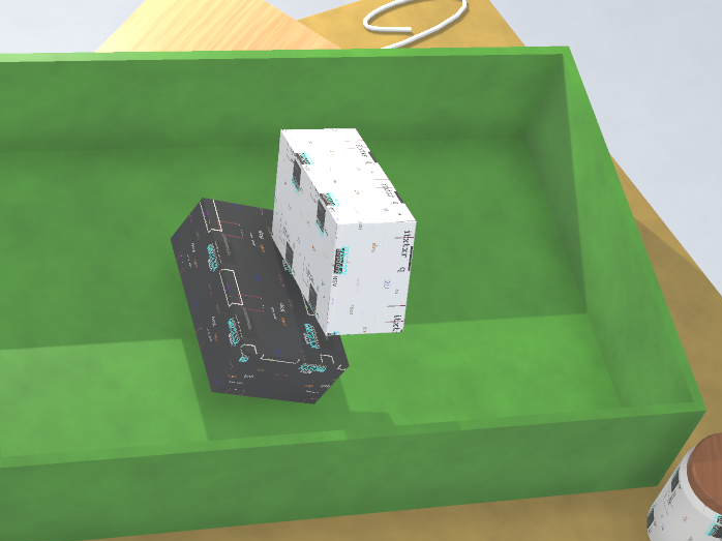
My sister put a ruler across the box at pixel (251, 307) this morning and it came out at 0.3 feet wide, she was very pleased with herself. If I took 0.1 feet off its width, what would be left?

0.2 feet

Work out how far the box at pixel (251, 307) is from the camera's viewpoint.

about 6.5 feet

